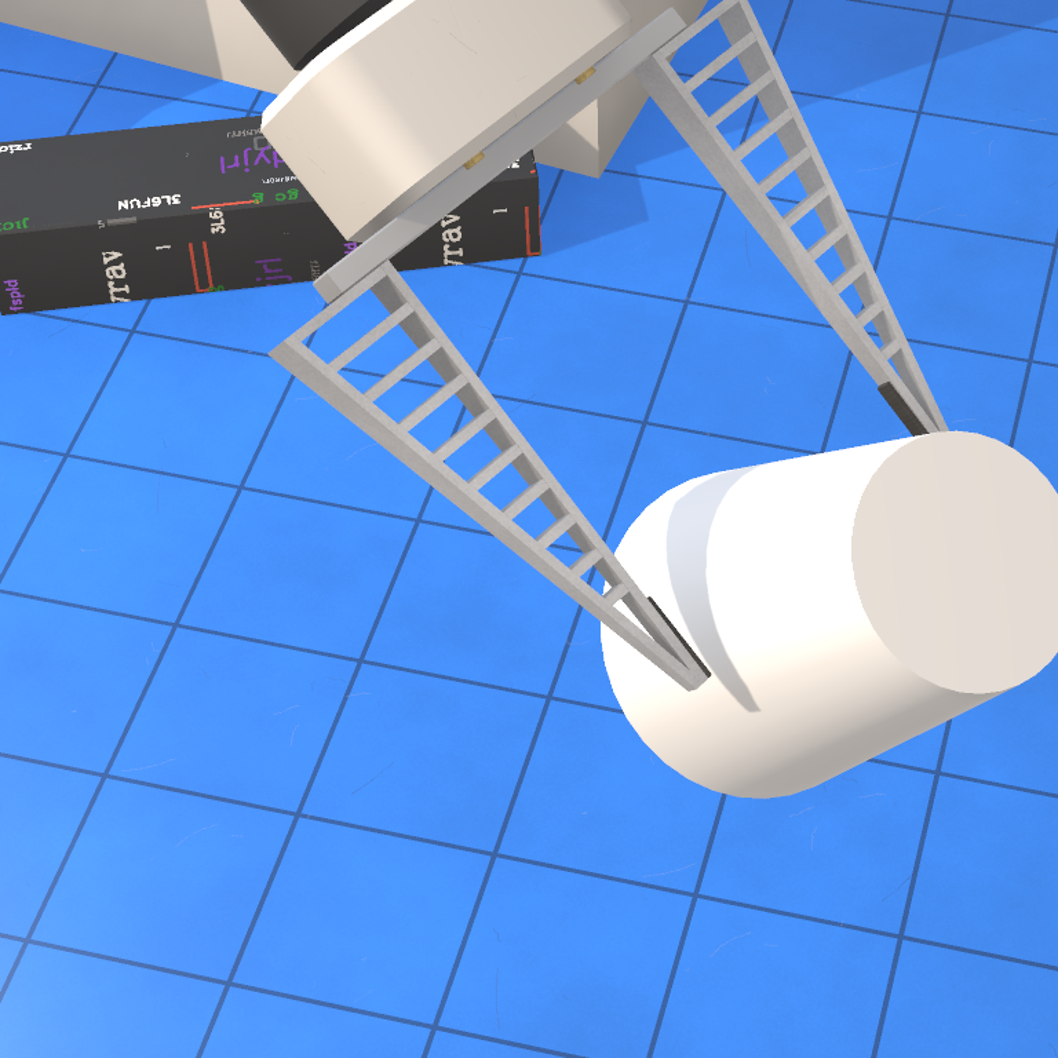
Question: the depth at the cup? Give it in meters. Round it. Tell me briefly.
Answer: The camera depth at the cup is 0.58 meters.

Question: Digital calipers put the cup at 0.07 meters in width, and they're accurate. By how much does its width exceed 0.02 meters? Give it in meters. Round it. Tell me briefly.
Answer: Going by the figure you gave, it's 0.05 meters.

